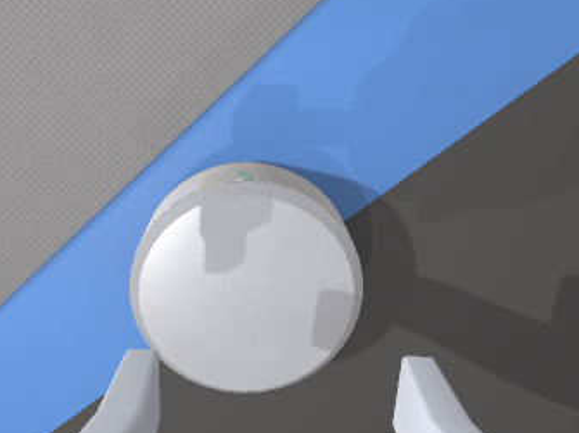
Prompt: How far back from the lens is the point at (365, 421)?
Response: Maybe 10.7 inches.

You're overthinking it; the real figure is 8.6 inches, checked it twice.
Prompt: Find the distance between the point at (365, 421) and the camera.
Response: That's given as 8.6 inches.

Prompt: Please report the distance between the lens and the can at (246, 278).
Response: 6.5 inches.

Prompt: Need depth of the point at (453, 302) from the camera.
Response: Depth: 8 inches.

